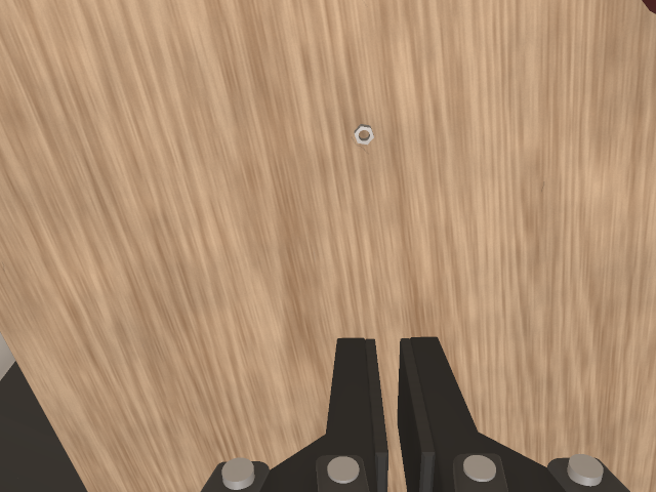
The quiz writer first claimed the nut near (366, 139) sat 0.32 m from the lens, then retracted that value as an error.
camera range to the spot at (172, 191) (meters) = 0.33
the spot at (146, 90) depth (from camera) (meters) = 0.31
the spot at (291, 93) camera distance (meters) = 0.31
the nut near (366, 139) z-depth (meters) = 0.31
